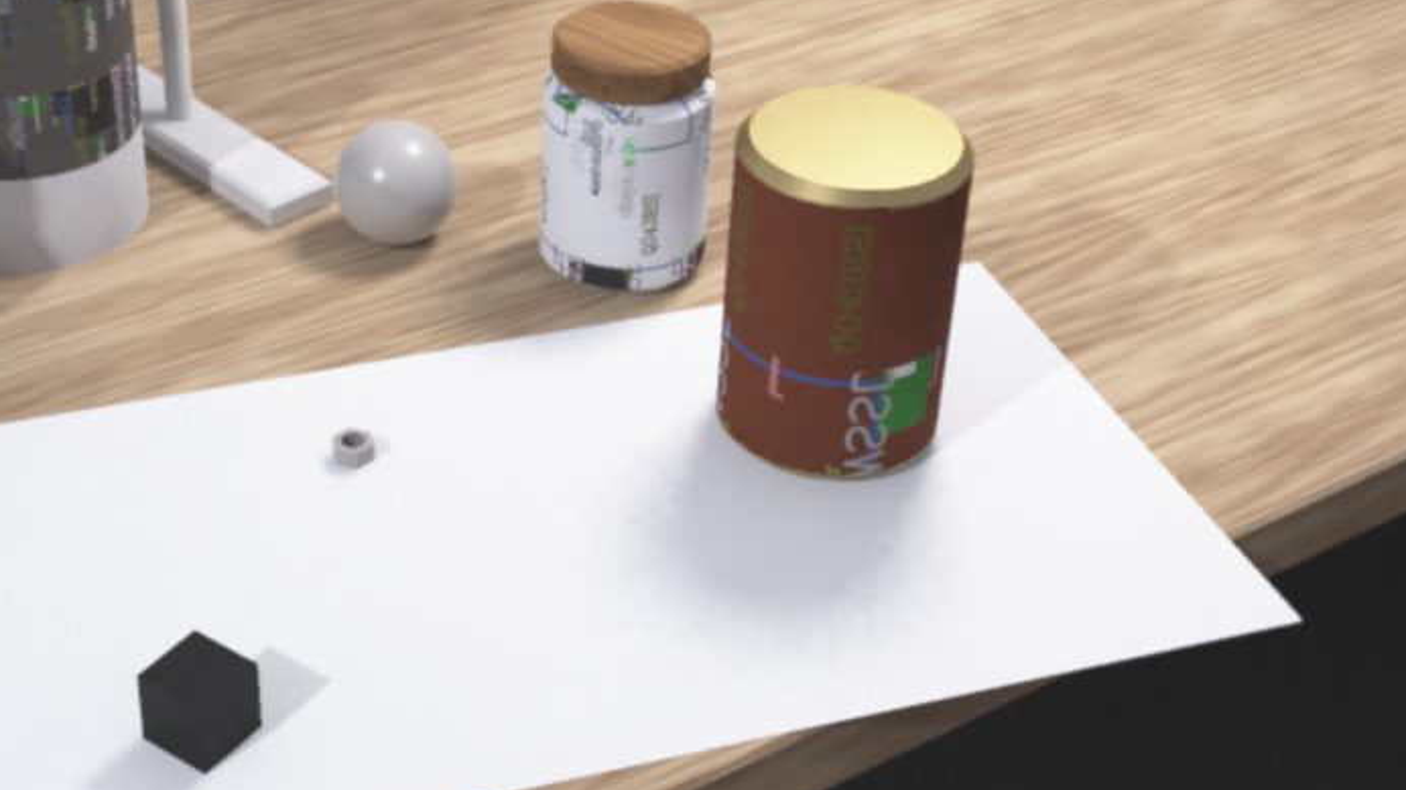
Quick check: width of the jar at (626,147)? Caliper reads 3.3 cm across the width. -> 3.3 cm wide.
